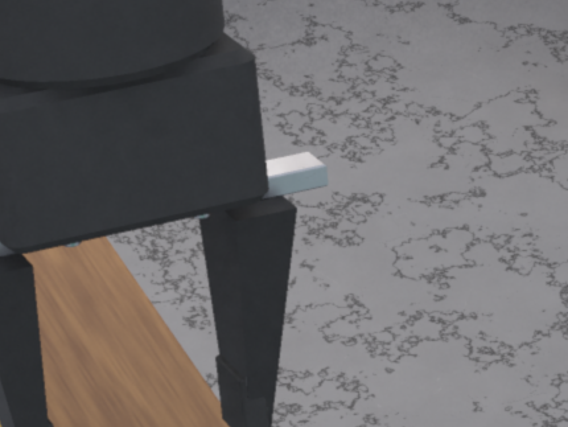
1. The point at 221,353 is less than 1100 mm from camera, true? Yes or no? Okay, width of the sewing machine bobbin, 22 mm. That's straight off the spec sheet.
yes
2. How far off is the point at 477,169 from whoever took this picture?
3138 mm
